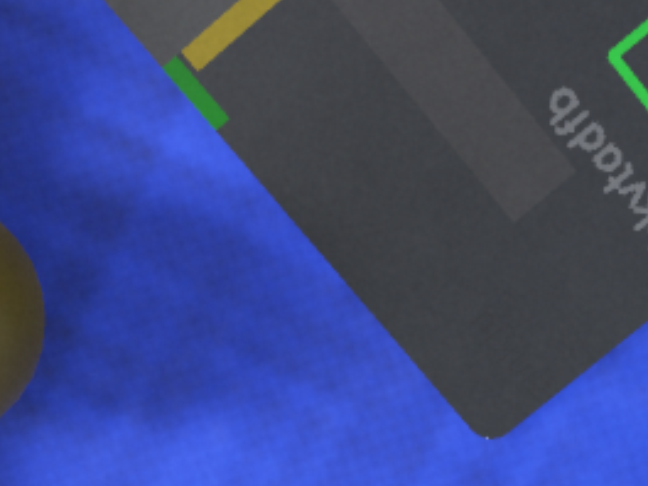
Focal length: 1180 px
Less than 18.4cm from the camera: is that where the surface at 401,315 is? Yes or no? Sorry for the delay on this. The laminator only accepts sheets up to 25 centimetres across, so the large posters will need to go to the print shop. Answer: Yes.
